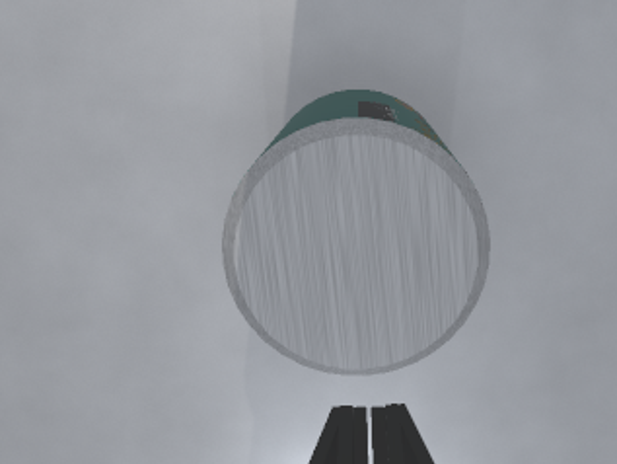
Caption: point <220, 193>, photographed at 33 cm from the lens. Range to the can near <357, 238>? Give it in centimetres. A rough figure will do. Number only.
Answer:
21
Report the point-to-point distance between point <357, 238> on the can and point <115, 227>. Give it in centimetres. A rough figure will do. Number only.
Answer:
17
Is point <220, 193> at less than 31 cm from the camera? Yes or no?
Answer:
no
